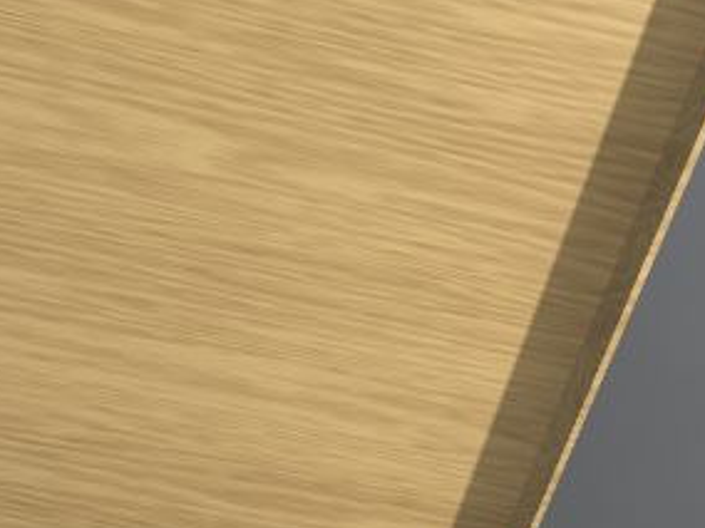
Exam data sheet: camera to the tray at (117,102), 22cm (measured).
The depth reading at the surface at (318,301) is 24.8cm.
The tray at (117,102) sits 22cm from the camera.
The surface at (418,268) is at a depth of 24.6cm.
